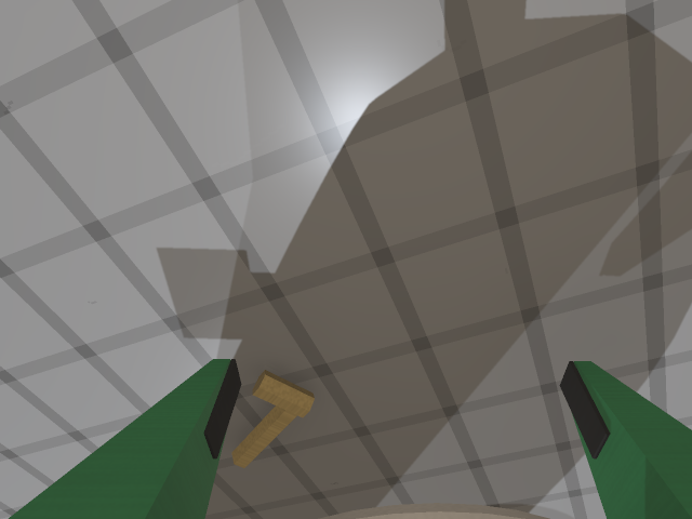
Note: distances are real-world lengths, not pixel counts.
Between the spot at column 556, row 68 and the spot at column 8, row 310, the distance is 0.188 m.
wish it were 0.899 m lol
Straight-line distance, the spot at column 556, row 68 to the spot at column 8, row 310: 0.188 m.
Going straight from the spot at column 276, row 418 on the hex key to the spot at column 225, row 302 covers 0.052 m.
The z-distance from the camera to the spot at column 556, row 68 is 0.098 m.
